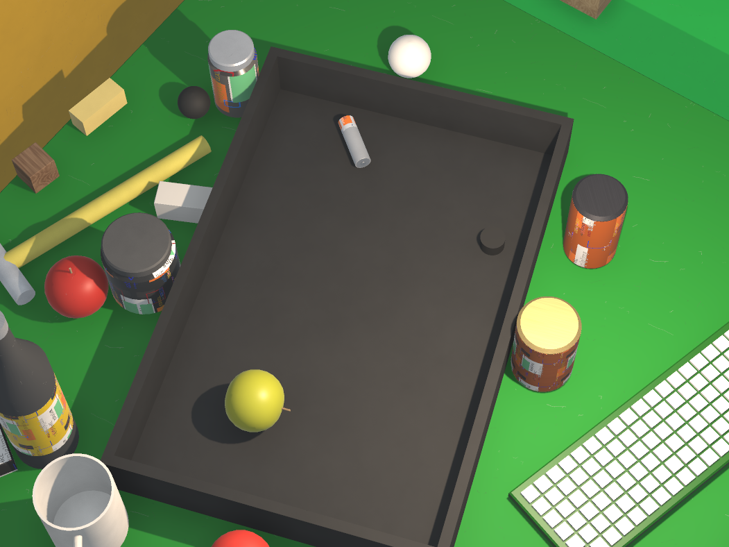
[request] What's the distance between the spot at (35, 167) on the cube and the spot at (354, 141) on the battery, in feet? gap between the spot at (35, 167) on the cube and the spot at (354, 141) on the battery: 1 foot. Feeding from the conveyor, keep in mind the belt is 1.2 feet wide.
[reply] Straight line: 1 foot.
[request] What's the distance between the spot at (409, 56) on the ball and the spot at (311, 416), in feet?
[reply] It comes to 1.2 feet.
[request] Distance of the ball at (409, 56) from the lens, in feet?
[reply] That's 5.1 feet.
